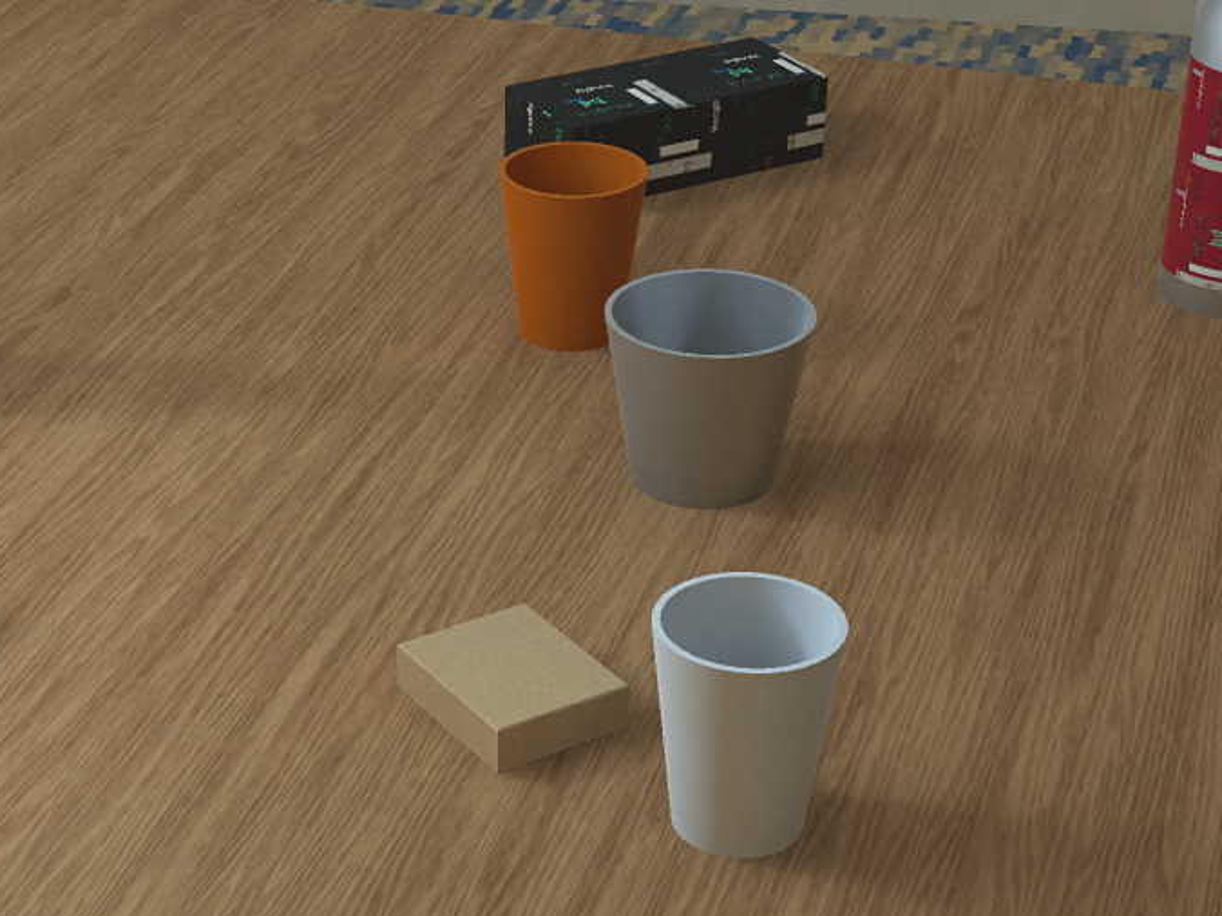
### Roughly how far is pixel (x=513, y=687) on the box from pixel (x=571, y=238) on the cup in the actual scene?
About 0.331m.

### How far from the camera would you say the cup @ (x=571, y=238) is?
Its depth is about 1.311m.

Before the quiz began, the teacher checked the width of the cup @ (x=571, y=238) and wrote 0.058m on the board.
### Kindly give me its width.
No need to estimate: it's 0.058m.

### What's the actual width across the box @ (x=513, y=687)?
0.065m

